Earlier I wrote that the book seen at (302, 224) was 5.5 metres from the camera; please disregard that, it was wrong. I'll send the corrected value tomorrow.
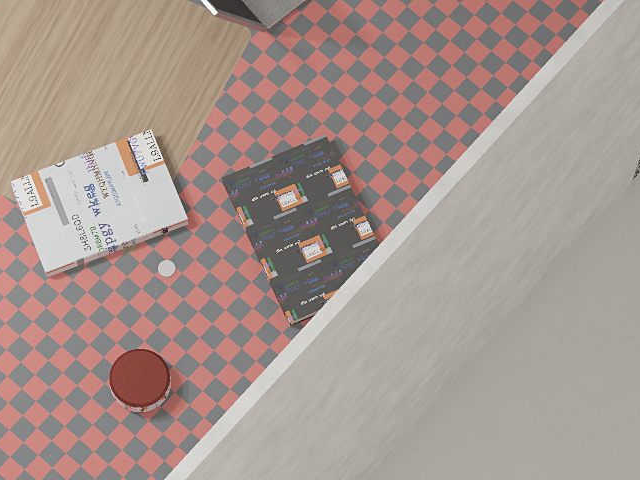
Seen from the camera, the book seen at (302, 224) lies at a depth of 4.25 metres.
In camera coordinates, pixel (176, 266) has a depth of 4.25 metres.
